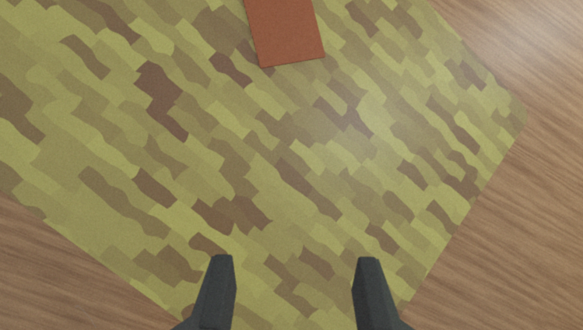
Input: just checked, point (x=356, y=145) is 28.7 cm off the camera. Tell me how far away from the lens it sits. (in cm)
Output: 28.7 cm
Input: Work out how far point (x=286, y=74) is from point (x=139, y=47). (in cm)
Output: 11.1 cm
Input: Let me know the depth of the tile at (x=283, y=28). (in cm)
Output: 27.3 cm
